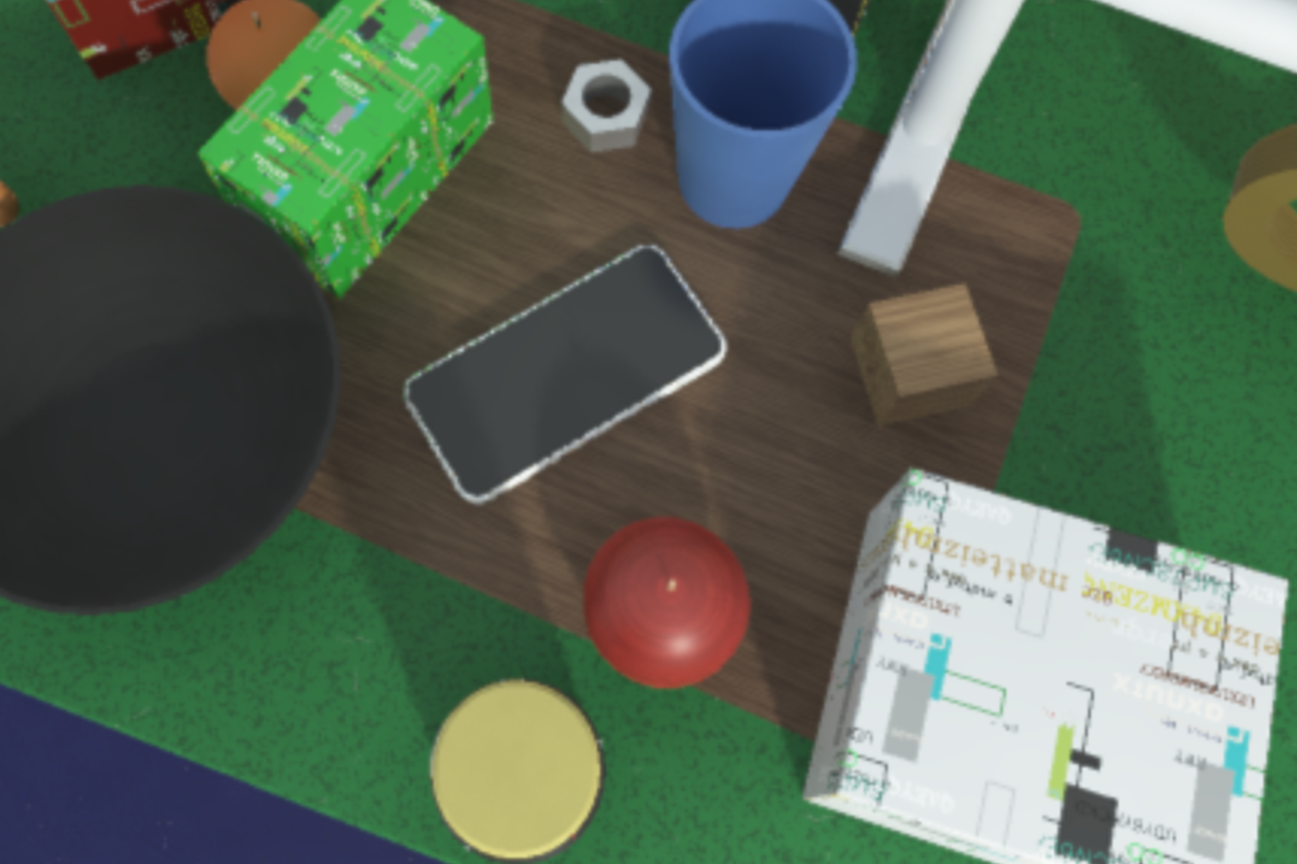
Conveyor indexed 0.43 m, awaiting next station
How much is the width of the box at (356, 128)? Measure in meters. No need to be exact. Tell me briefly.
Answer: Edge to edge, the box at (356, 128) spans 0.12 m.
